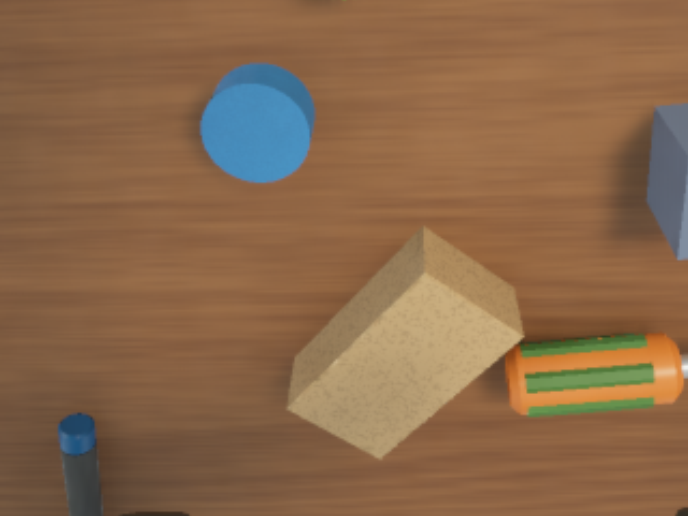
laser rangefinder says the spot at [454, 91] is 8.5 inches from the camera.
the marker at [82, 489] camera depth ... 12.1 inches.
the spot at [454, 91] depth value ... 8.5 inches.
